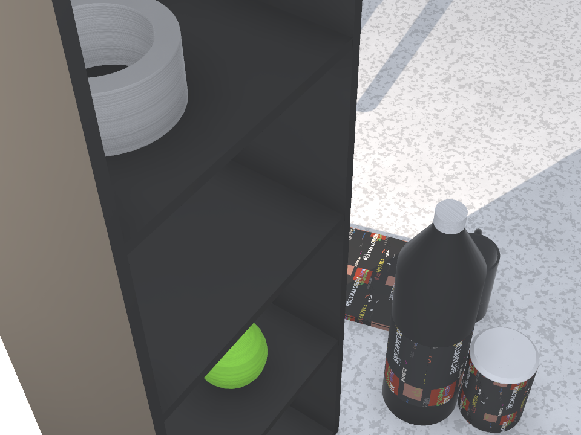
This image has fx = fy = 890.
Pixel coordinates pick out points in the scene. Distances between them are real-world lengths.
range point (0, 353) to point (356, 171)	22 inches
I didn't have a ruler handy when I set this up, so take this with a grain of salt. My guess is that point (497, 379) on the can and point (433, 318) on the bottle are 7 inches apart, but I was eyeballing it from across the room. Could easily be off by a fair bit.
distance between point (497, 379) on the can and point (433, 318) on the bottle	5 inches
